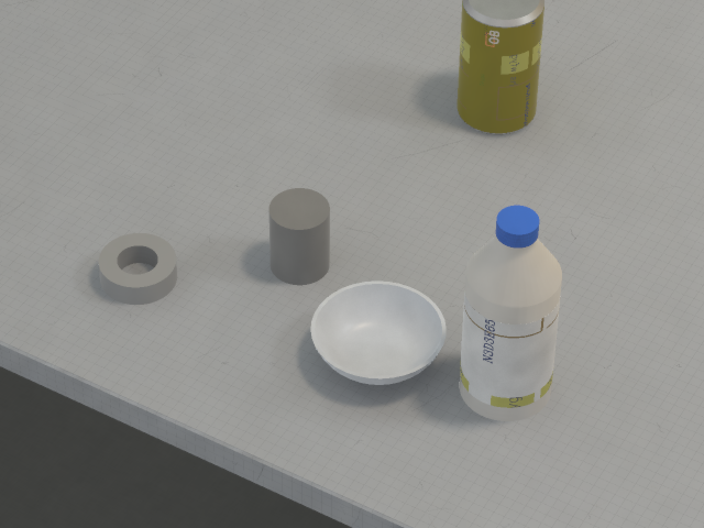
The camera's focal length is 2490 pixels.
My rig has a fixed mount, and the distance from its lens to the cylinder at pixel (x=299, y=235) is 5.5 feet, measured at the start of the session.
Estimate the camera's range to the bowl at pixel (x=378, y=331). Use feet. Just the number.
5.5
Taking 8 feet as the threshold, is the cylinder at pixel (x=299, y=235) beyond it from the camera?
no
